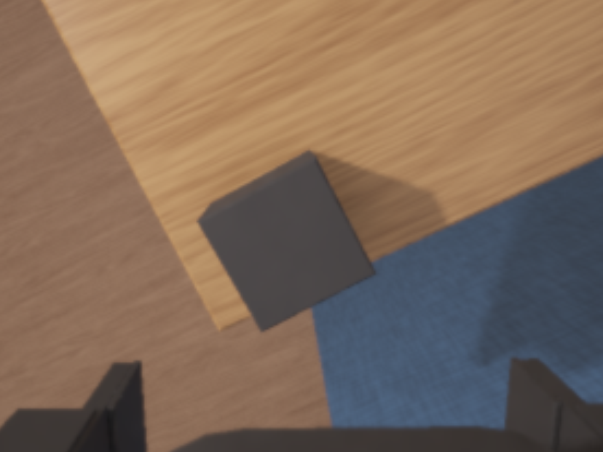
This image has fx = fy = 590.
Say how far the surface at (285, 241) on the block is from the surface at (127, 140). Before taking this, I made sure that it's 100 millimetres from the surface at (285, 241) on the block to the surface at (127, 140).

100 millimetres

